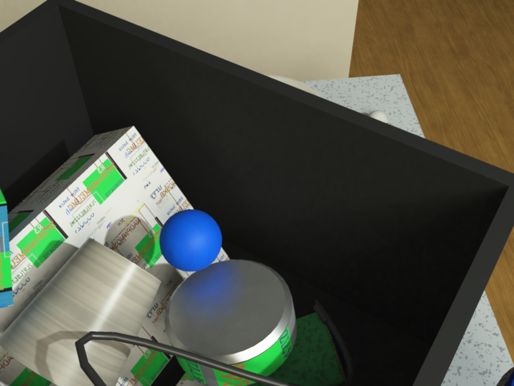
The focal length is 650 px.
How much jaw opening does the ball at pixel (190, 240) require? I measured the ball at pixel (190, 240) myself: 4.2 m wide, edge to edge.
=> That 4.2 m doesn't fit this picture. I'd estimate 4.2 centimeters.
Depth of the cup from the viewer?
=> Estimated at 39 centimeters.
